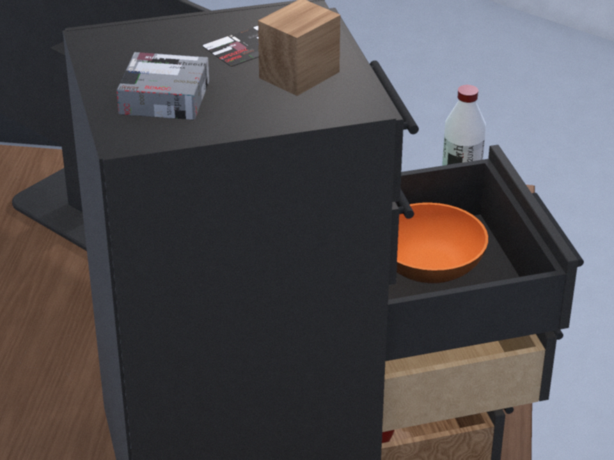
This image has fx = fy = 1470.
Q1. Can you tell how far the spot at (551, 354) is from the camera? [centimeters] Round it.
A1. Maybe 168 cm.

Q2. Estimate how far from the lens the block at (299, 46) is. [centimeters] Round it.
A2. Around 142 cm.

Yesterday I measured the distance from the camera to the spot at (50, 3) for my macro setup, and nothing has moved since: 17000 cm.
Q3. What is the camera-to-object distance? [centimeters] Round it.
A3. About 206 cm, going by the photo. Is 17000 cm a typo?

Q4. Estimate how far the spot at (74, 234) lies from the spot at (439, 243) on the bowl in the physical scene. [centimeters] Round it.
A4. About 63 cm.

